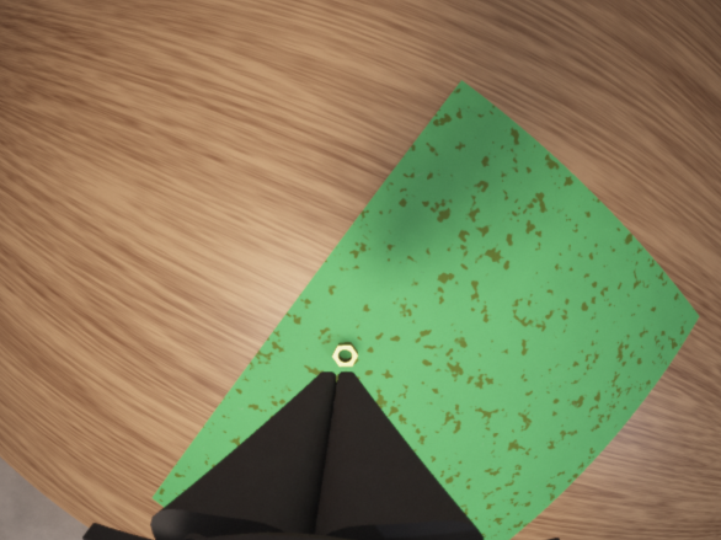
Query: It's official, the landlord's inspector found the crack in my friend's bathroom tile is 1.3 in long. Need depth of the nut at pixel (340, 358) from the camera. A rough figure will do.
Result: 9 in
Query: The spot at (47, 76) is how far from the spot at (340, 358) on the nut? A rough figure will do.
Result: 12 in
